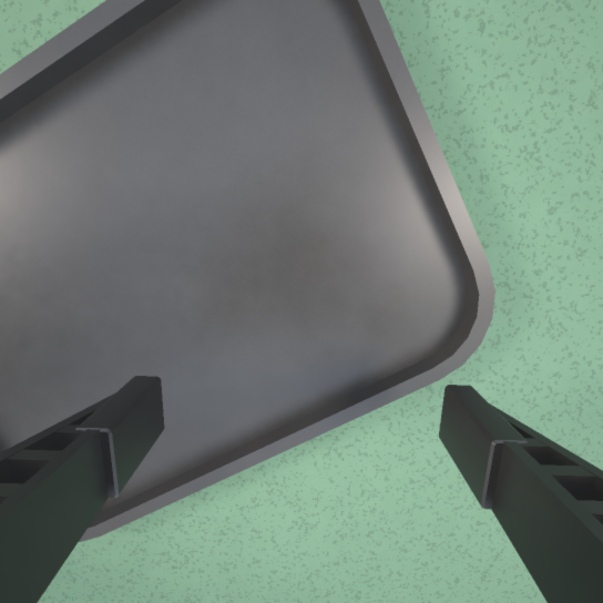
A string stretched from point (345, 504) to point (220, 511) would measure 5.8 cm.
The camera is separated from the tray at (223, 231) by 12.9 cm.
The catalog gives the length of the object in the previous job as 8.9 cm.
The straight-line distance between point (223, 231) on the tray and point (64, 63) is 7 cm.
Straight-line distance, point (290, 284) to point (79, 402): 10.2 cm.
